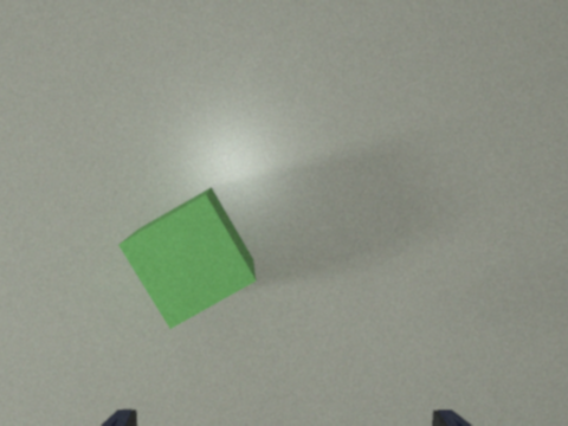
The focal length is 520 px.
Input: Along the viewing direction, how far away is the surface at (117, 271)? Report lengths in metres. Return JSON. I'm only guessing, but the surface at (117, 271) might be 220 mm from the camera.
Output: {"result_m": 0.212}
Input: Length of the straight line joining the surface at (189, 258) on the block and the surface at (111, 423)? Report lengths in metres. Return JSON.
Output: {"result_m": 0.057}
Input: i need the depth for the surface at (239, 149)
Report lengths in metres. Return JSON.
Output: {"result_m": 0.21}
